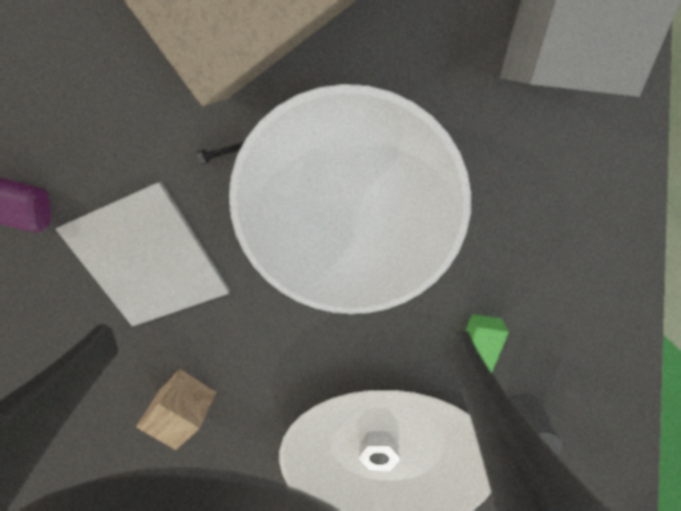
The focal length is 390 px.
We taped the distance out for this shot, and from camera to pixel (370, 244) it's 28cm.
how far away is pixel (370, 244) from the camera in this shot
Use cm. 28 cm
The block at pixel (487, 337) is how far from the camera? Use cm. around 29.8 cm
